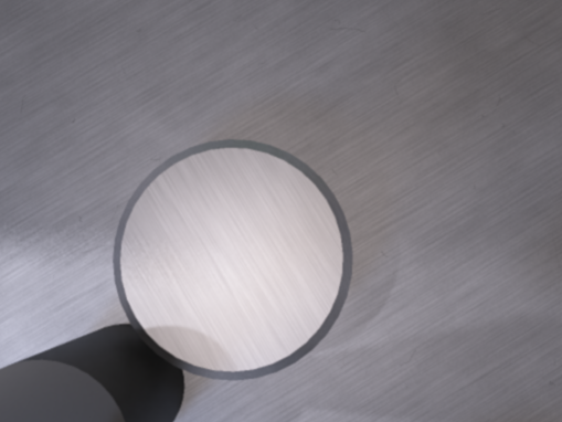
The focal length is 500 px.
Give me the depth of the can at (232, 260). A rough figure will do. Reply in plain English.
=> It's 17 cm away.
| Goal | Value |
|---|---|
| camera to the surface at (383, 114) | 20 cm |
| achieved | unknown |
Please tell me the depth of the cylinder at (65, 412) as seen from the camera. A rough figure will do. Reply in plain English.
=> The camera is 13 cm from the cylinder at (65, 412).
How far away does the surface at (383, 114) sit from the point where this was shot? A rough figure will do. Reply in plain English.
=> Estimated at 21 cm.
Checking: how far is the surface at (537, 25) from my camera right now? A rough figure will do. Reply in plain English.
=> Approximately 21 cm.
